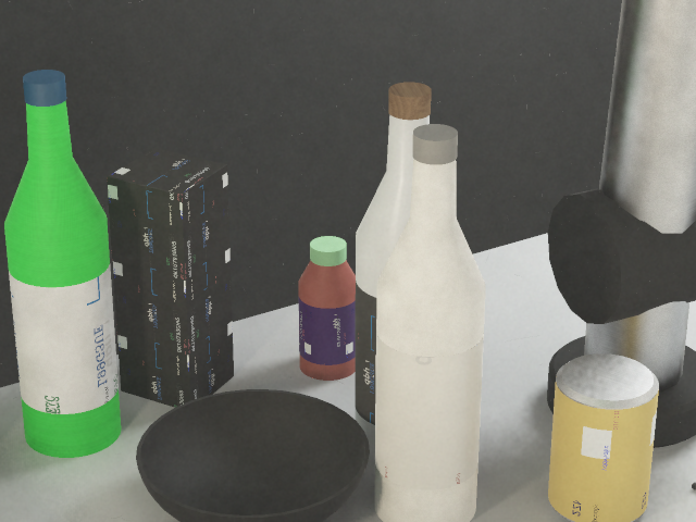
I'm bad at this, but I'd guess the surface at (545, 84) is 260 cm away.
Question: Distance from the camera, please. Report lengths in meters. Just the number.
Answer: 1.96

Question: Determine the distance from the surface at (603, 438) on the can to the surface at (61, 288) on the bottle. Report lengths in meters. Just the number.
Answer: 0.41

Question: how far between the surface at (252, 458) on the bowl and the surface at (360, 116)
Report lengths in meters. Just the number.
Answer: 0.61

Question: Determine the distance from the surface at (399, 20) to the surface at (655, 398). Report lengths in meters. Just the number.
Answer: 0.71

